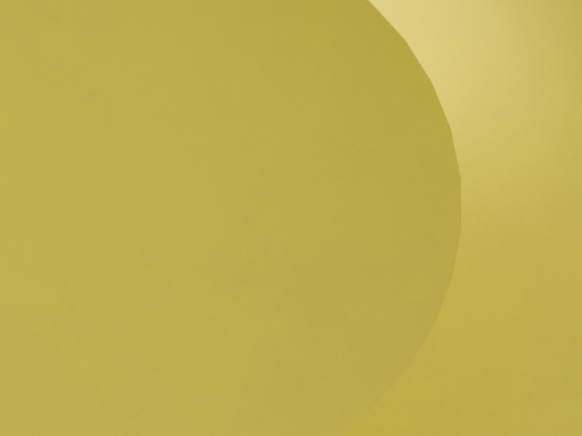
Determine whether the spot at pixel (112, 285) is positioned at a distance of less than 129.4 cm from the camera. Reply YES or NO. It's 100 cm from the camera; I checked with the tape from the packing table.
YES
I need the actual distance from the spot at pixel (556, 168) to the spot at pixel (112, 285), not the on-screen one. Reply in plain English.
Straight line: 10.4 cm.
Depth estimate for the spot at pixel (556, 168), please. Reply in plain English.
The depth is 100.6 cm.
